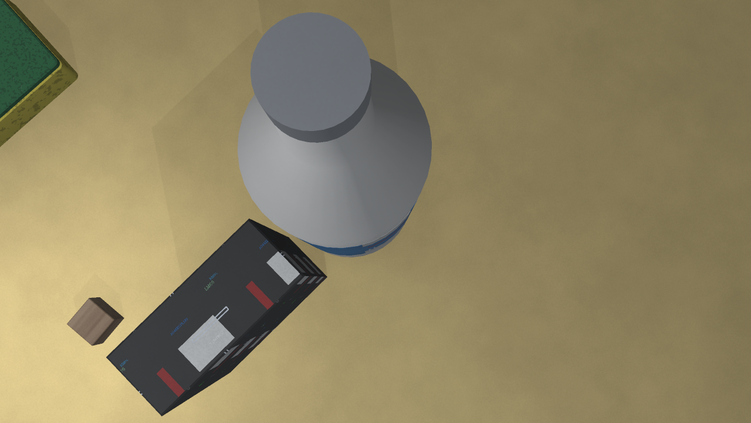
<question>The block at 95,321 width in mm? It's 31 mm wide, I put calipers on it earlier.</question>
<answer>31 mm</answer>
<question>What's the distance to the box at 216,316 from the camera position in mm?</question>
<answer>454 mm</answer>
